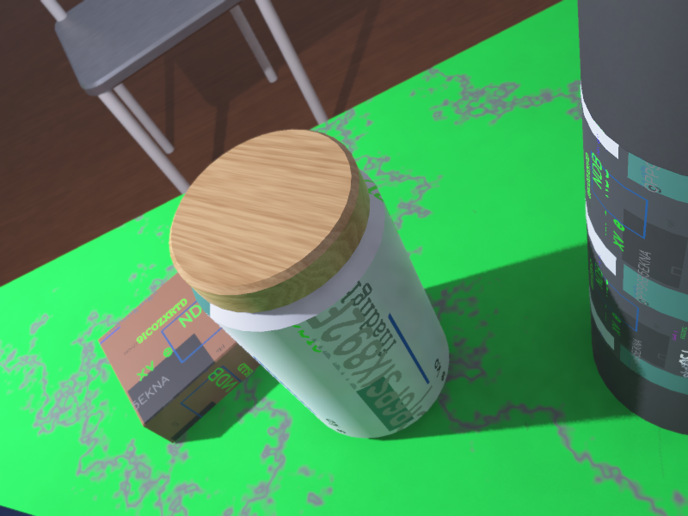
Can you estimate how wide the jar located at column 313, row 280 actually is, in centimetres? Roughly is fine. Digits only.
7
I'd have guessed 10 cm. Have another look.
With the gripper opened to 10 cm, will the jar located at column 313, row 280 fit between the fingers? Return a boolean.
true
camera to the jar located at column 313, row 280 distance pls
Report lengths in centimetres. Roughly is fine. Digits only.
18
